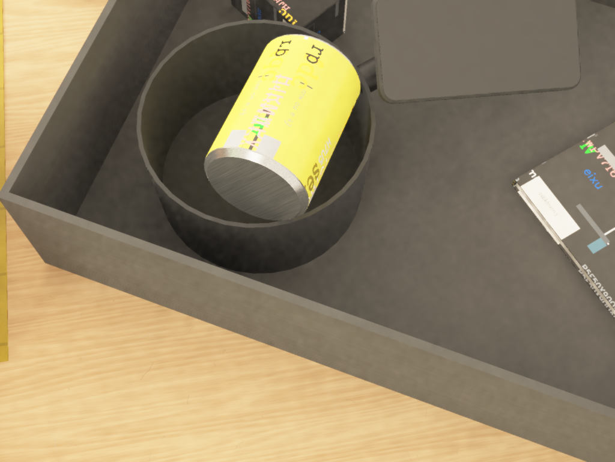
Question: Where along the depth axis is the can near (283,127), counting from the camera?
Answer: 56.1 cm

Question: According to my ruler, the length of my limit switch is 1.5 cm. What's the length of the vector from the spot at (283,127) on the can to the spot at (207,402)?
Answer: 21.8 cm

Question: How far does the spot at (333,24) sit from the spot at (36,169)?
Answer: 28.2 cm

